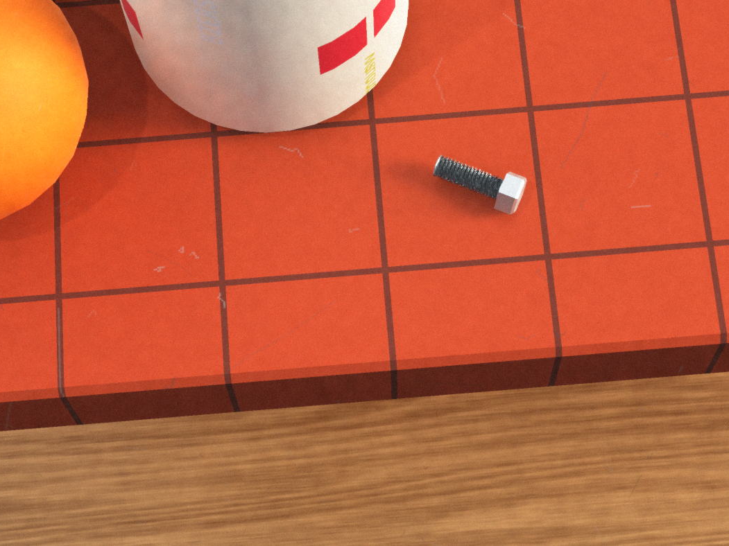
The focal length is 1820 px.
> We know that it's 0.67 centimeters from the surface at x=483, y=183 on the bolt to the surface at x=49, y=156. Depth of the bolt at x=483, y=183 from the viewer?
45.3 centimeters
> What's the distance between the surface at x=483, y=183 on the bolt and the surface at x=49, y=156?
0.67 centimeters can't be right. It looks like about 10.7 centimeters.
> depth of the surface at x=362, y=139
46.5 centimeters
